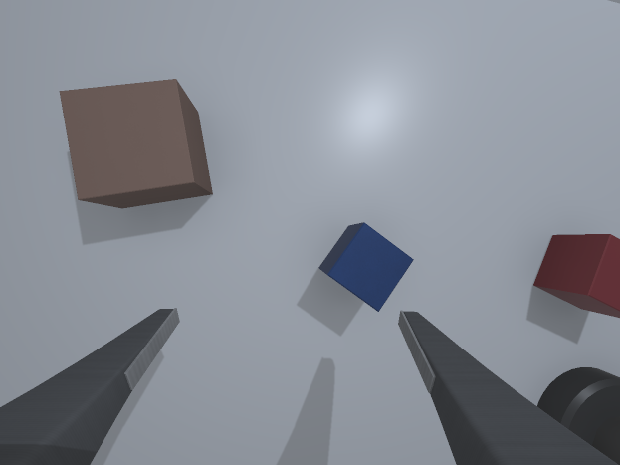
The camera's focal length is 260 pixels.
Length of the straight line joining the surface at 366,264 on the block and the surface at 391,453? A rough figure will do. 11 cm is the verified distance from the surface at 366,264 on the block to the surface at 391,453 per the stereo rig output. 11 cm
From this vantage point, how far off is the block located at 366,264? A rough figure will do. About 11 cm
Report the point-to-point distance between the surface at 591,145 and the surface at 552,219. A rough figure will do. About 5 cm
